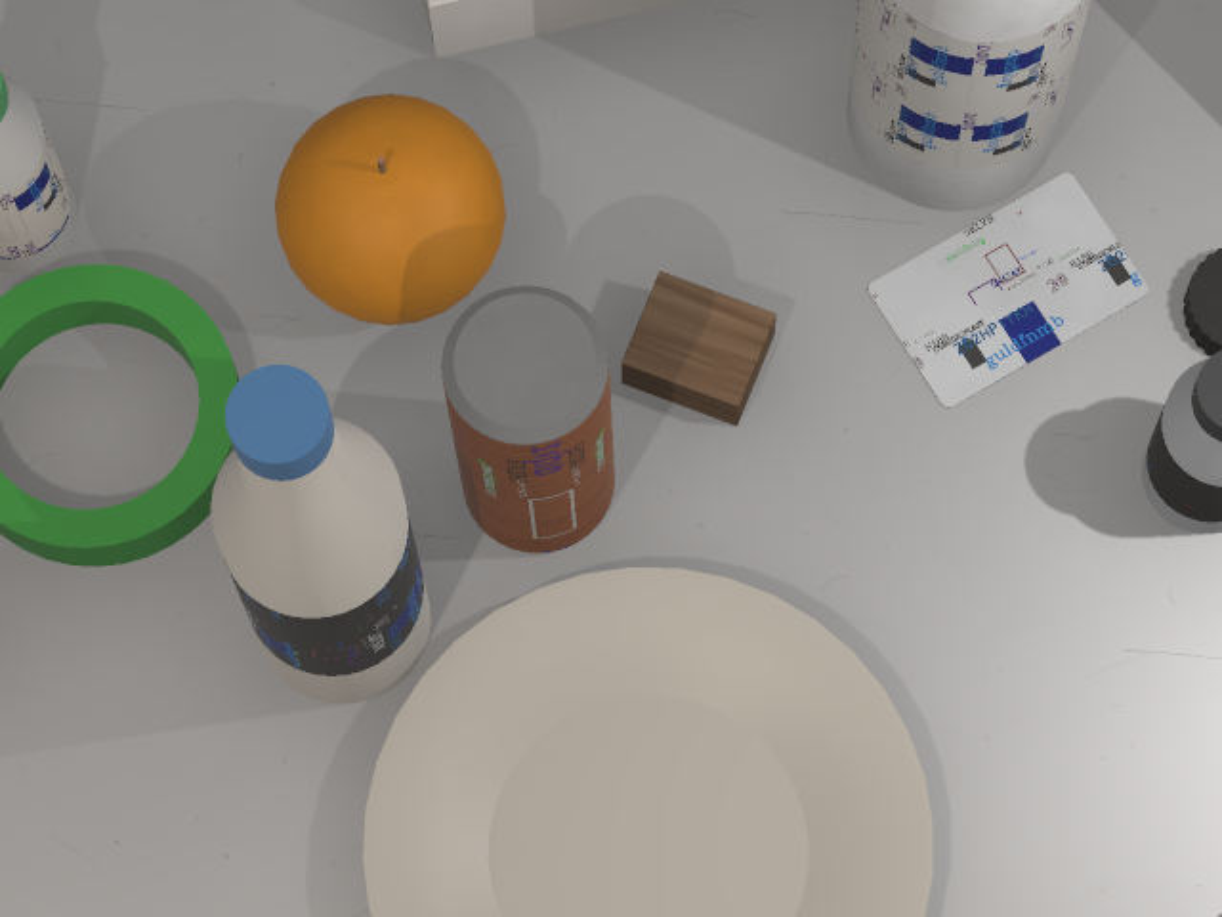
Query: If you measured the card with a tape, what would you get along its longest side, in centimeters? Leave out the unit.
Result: 8.5
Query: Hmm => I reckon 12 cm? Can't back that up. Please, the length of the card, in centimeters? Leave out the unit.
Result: 8.5
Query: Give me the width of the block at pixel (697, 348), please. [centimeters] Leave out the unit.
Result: 4.6
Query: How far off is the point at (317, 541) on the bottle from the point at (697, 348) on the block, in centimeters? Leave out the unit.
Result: 21.4
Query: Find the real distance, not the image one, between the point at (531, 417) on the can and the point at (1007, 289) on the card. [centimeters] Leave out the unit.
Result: 22.9
